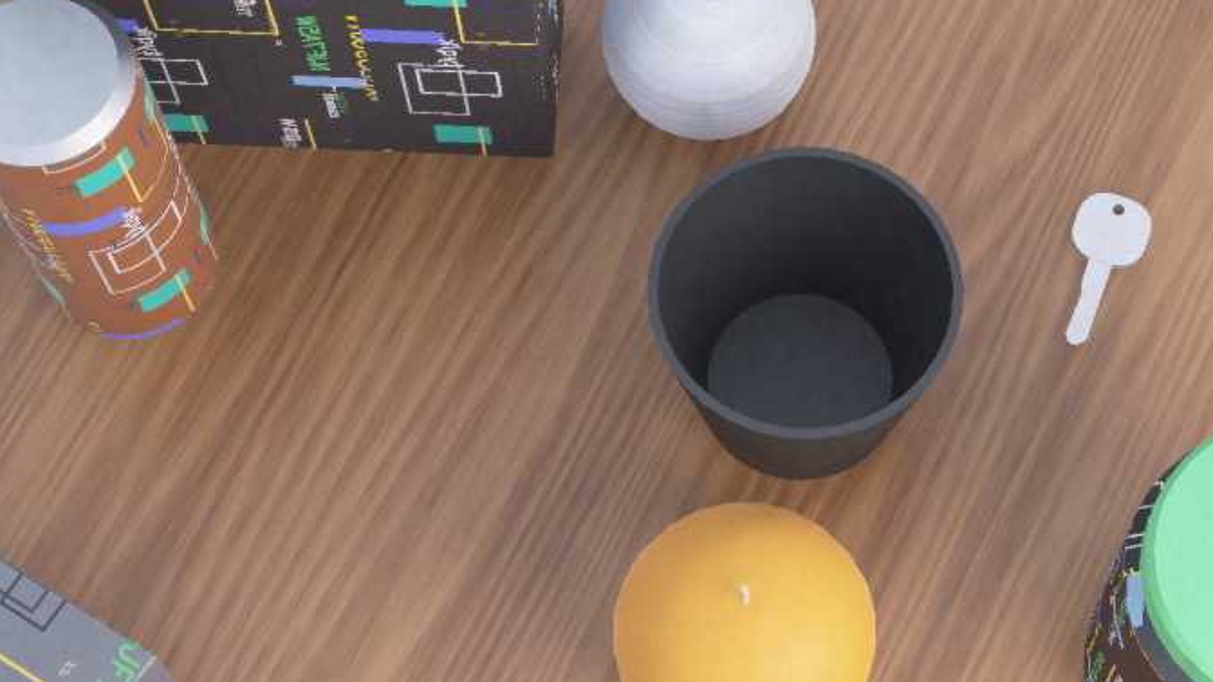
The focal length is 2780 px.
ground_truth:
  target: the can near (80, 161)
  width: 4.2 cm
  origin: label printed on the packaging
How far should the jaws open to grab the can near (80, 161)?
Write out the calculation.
Physical size = 4.2 cm (from the question)
Answer: 4.2 cm
